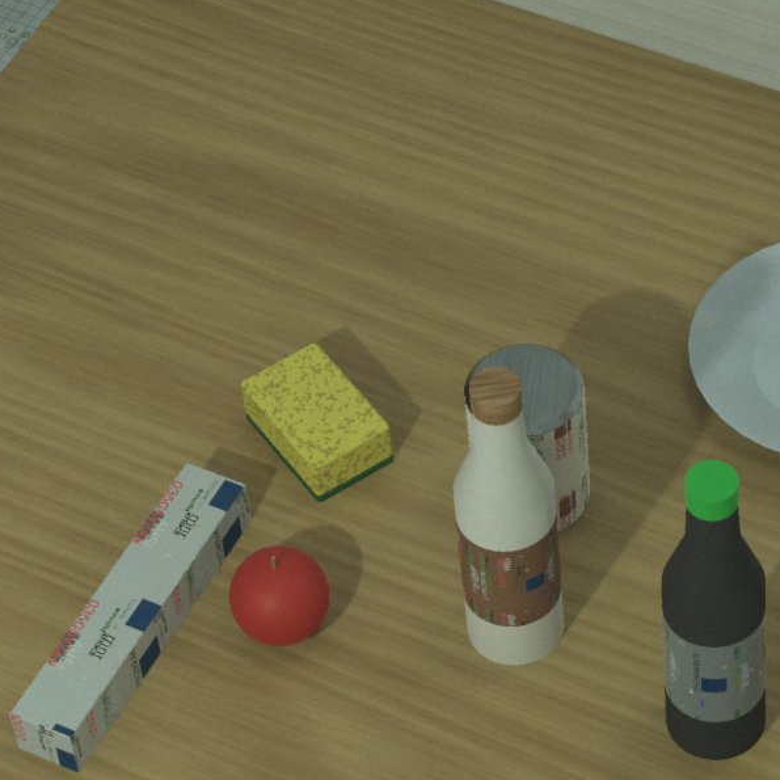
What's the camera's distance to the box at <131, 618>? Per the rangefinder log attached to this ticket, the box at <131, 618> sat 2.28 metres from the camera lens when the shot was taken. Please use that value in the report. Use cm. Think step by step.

Distance ≈ 228.0 cm (your figure)
So the depth is 228.0 cm.
